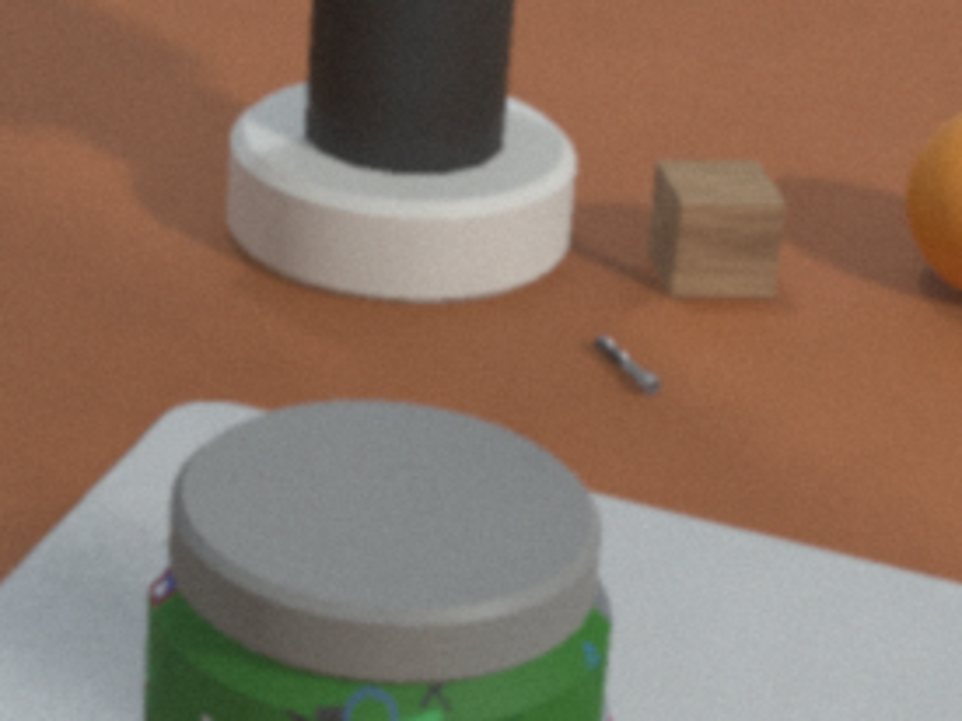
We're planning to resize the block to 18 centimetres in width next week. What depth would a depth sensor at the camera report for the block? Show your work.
Actual span ≈ 4.0 cm
Edge pixels: (652, 229), (781, 229)
Span in the image = 781 - 652 = 129 px
Focal length ≈ 2990 px
Distance from the camera = focal length * actual span / span in the image = 2990 * 4.0 / 129 = 92.7 cm
